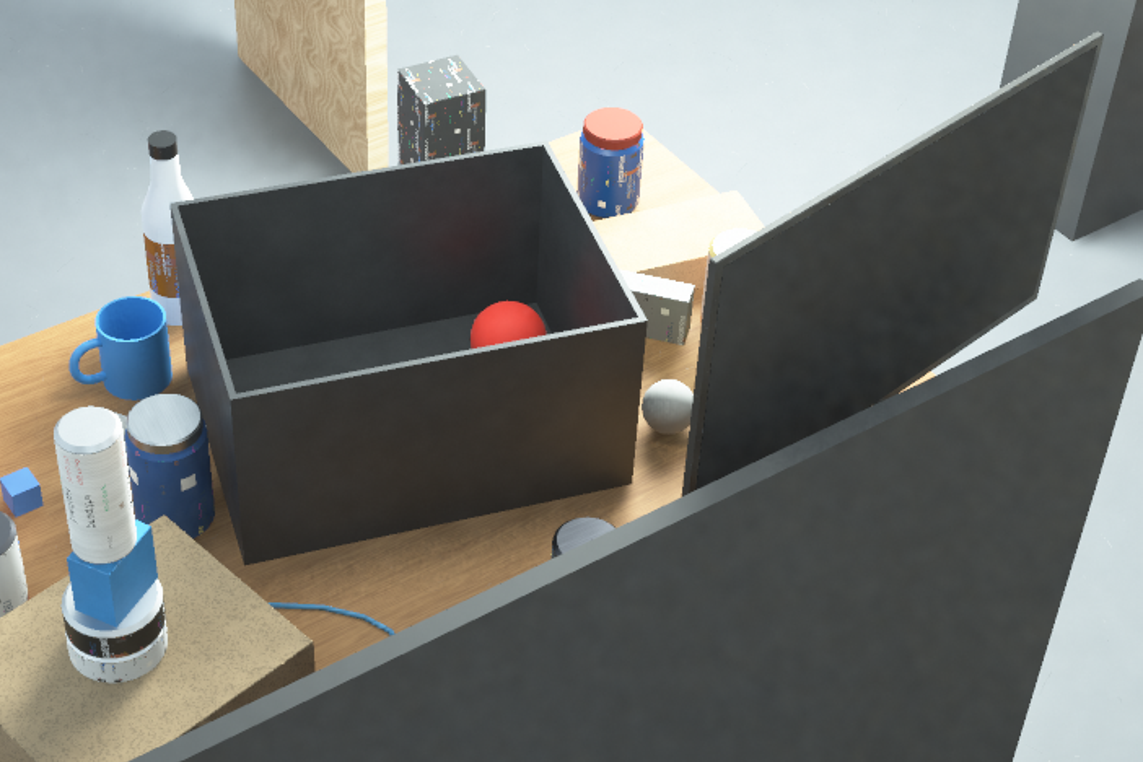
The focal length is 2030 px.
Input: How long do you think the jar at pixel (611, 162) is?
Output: 13 cm
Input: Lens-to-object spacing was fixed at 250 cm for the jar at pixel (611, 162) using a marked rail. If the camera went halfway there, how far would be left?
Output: 125 cm
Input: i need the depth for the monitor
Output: 201 cm
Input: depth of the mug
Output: 224 cm
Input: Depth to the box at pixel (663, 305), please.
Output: 235 cm
